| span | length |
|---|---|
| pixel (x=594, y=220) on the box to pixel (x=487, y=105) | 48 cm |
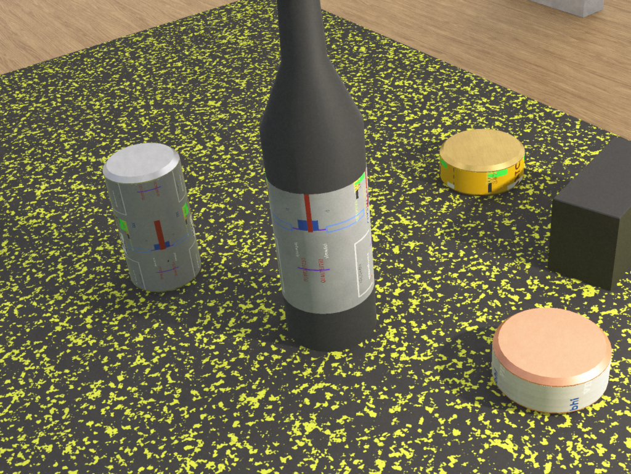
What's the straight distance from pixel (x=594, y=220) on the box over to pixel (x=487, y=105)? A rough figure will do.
48 cm
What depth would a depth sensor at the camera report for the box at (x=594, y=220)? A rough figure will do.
96 cm
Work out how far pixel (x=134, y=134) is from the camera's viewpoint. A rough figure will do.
143 cm
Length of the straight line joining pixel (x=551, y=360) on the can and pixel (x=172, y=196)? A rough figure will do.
45 cm
